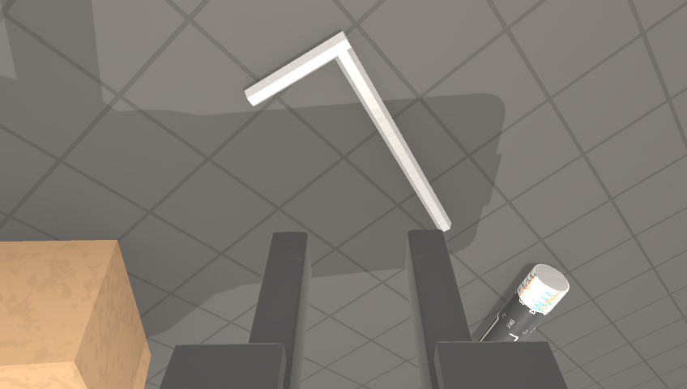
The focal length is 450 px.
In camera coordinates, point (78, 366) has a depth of 11.2 cm.
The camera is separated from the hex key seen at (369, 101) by 11.8 cm.
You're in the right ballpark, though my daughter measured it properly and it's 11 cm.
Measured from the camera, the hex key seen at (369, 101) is 11 cm away.
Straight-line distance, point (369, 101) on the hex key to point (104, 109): 6.3 cm.
